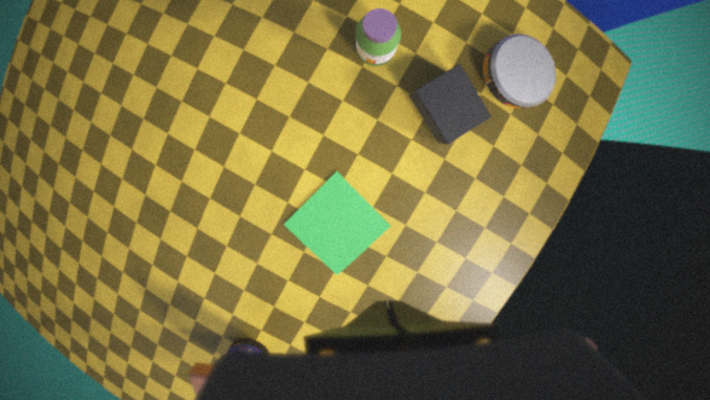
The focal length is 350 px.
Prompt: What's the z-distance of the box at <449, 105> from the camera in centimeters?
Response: It's roughly 33.2 centimetres from the lens.

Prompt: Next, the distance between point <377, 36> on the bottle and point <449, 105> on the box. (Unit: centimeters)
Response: It comes to 10.4 centimetres.

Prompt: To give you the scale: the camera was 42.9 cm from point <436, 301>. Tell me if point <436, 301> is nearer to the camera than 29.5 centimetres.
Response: No.

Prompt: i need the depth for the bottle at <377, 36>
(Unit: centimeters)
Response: The camera is 27.9 centimetres from the bottle at <377, 36>.

